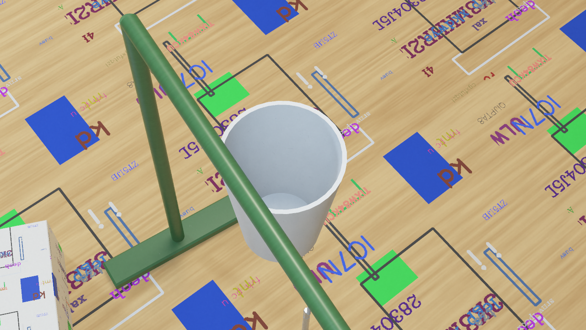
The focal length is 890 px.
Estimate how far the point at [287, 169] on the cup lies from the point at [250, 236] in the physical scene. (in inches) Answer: 2.4
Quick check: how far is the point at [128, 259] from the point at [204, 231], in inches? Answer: 3.2
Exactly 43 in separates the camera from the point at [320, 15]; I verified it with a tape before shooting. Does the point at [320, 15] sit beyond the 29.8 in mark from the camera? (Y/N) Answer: Y.
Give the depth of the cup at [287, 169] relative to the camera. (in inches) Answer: 26
